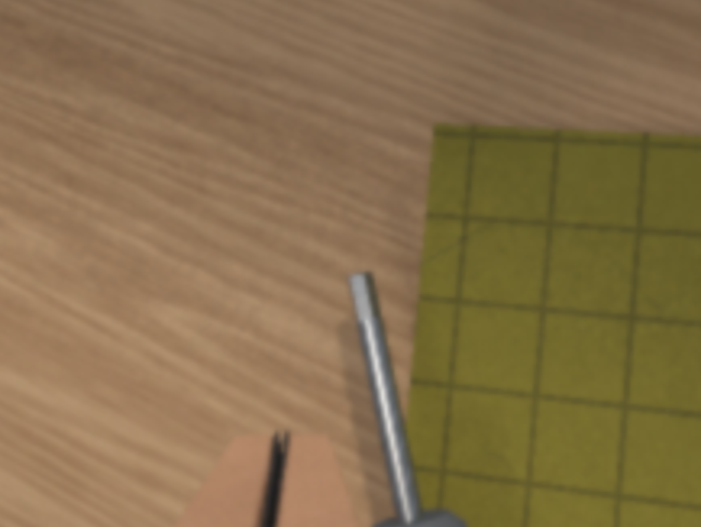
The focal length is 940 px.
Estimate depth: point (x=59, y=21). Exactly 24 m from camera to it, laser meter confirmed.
About 24.2 cm, going by the photo. Is 24 m a typo?
